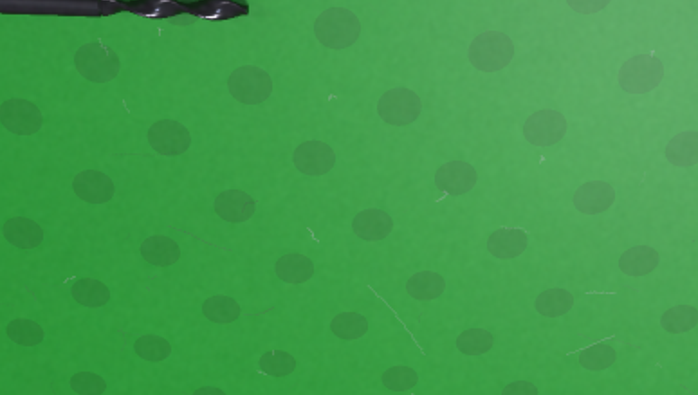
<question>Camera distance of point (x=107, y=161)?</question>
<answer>9.9 inches.</answer>
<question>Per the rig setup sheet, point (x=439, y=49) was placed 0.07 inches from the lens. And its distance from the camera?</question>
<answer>That 0.07 inches doesn't fit this picture. I'd estimate 9.1 inches.</answer>
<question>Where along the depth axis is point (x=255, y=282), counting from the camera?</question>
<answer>11 inches.</answer>
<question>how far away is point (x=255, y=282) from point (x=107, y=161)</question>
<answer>2.3 inches.</answer>
